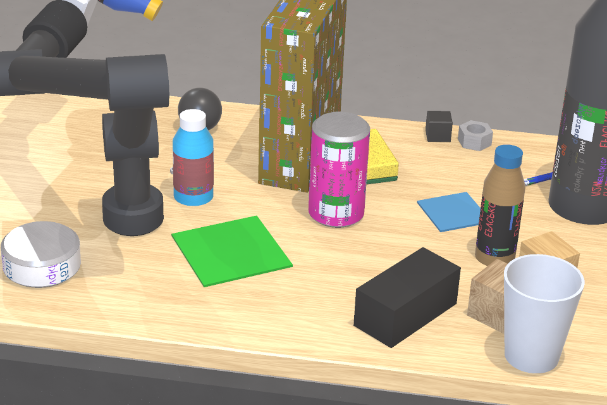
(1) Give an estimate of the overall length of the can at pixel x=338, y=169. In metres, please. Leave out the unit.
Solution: 0.13
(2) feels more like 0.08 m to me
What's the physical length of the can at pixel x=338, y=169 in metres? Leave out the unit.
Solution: 0.13
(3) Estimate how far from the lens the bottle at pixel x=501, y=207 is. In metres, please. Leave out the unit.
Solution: 1.52
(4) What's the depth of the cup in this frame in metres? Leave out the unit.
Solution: 1.37
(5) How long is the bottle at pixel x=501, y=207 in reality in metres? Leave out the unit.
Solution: 0.13
